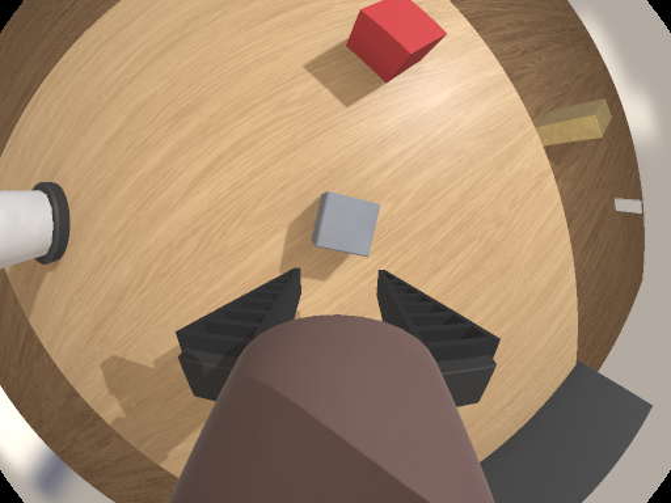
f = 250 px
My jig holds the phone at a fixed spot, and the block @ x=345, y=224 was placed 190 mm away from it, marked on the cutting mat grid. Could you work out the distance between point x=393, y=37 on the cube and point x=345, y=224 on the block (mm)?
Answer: 170
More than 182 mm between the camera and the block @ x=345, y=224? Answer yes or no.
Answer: yes
